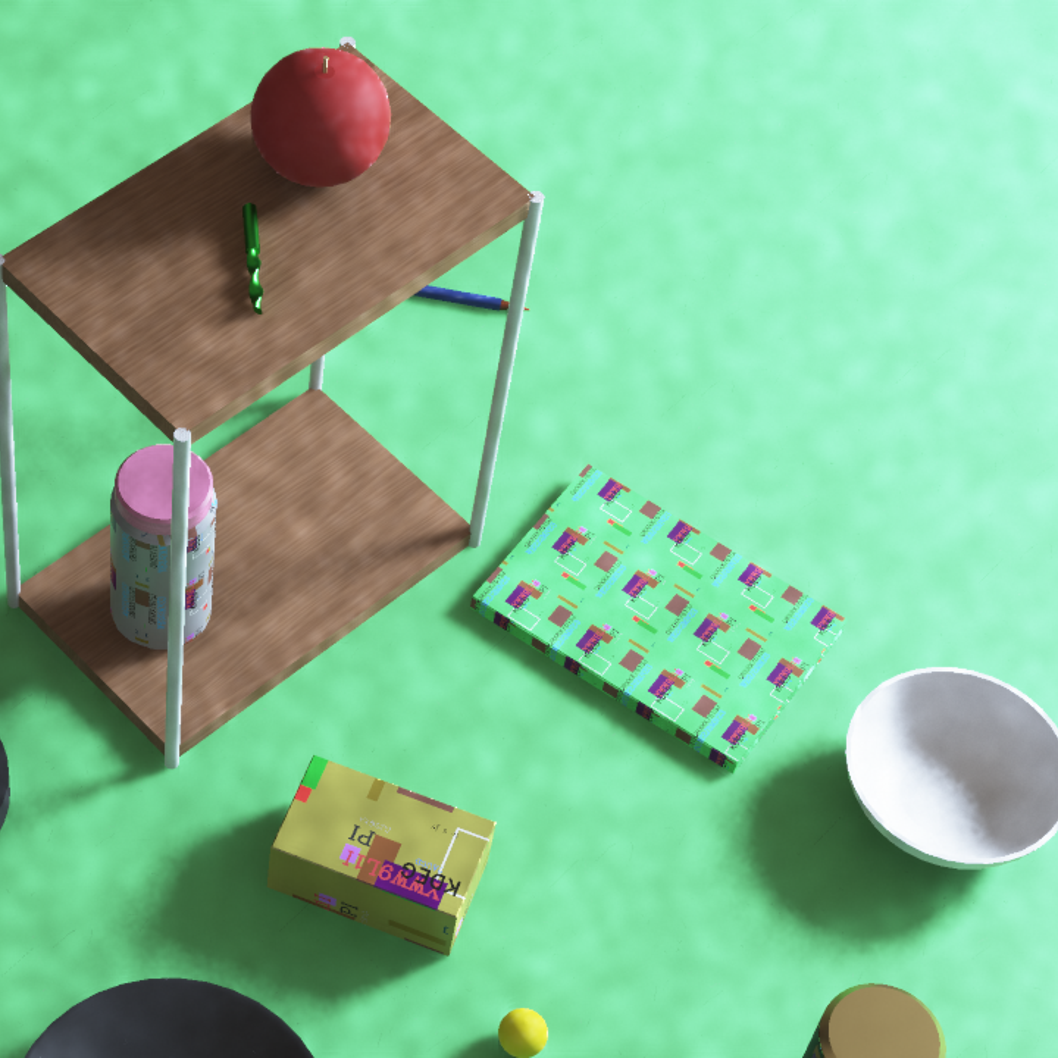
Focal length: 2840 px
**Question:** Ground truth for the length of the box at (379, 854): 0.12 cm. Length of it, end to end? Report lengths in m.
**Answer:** Roughly 0.12 m. The 0.12 cm figure must have the wrong number or unit.

